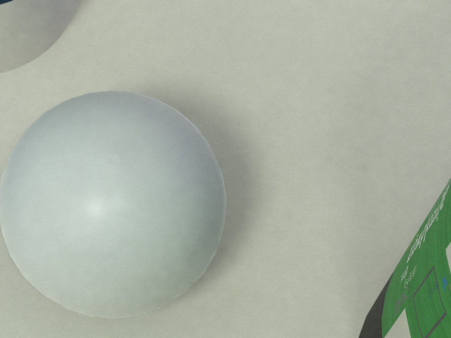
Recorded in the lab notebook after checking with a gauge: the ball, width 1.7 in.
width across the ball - 1.7 in
